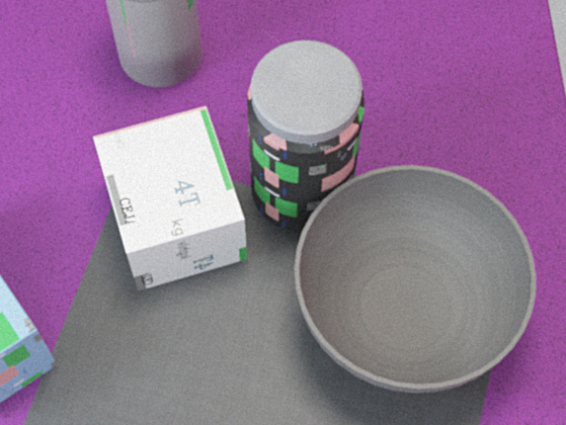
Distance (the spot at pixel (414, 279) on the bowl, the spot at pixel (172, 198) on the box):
19 centimeters
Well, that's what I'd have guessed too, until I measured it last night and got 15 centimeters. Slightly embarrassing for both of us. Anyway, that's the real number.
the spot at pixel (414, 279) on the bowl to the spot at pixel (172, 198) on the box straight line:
15 centimeters
